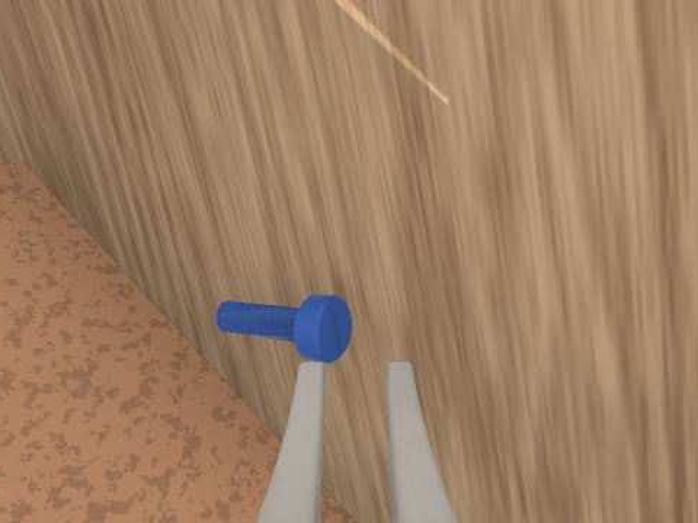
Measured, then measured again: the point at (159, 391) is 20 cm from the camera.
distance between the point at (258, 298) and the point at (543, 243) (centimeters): 9.6
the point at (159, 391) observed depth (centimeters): 20
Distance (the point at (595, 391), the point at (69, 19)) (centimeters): 19.6
